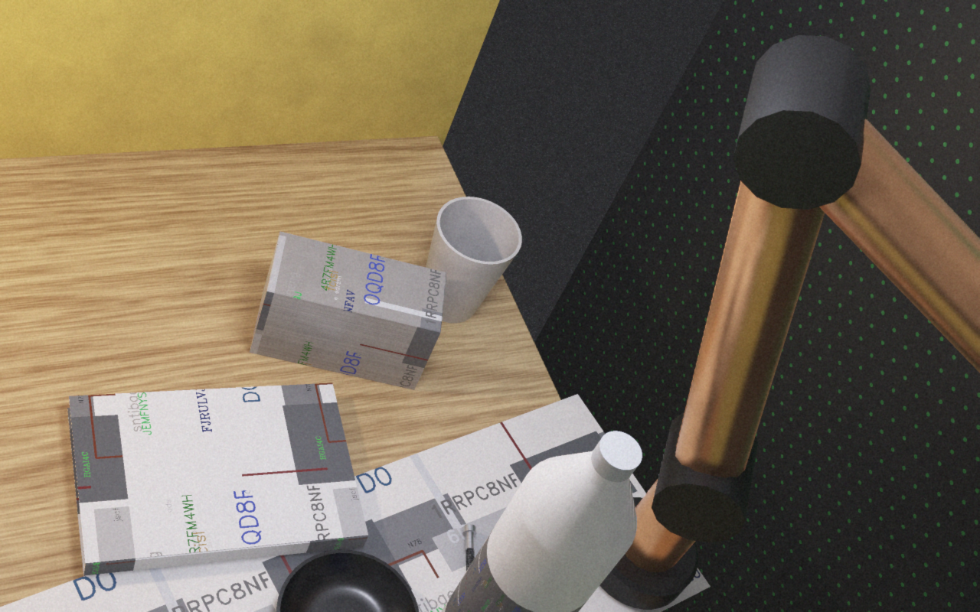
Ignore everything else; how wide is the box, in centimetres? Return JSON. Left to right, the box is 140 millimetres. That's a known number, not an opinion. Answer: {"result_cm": 14}
